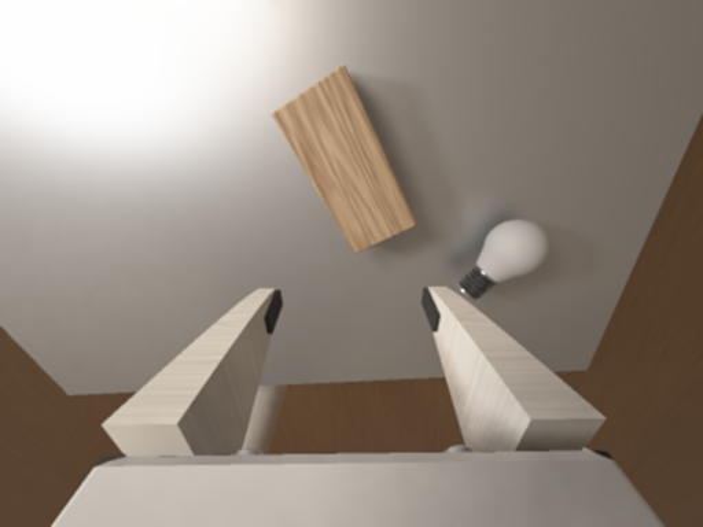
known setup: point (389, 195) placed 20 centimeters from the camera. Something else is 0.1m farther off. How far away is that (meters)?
0.3m

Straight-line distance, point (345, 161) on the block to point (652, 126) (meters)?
0.234m

